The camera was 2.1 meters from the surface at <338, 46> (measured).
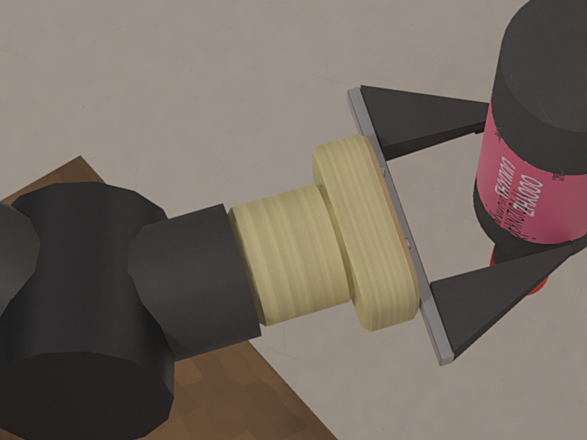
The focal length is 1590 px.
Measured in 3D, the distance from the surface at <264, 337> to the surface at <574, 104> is 1.328 meters.
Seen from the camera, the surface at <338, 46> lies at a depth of 2.1 meters.
